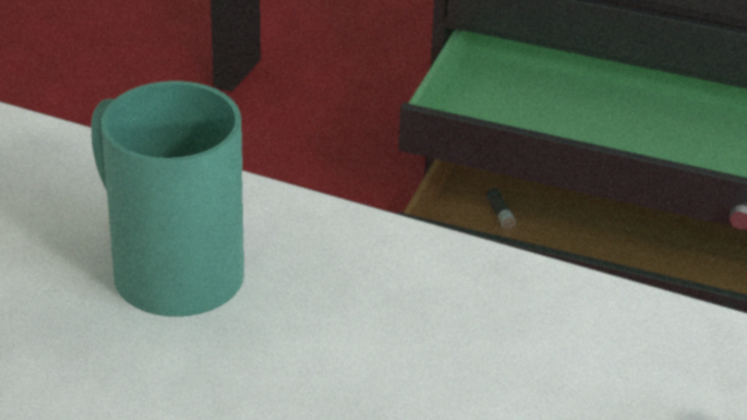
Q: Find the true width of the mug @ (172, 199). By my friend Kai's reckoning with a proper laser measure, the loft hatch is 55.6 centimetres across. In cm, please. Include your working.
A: Depth ~ 106.6 cm
Opposite edges: (108, 201), (242, 196)
Size in the image = sqrt((242 - 108)**2 + (201 - 196)**2) = 134 px
Focal length ~ 1950 px
True size = depth * size in the image / focal length = 106.6 * 134 / 1950 = 7.3 cm
